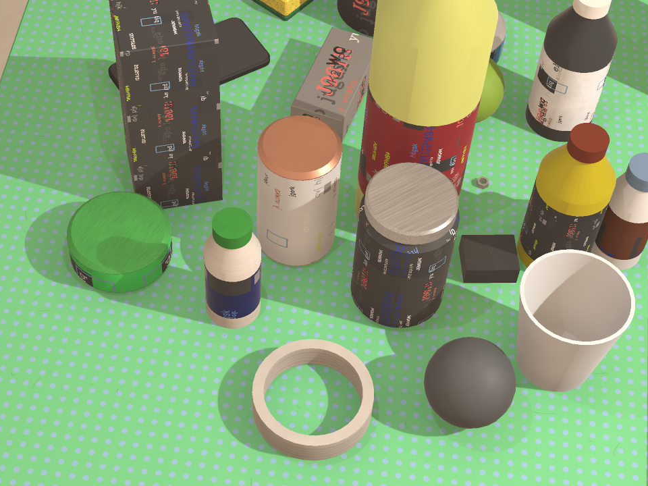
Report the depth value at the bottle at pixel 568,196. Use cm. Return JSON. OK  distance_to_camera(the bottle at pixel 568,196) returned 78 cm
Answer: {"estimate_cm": 78}
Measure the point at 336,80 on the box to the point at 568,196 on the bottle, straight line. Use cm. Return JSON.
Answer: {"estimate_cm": 20.8}
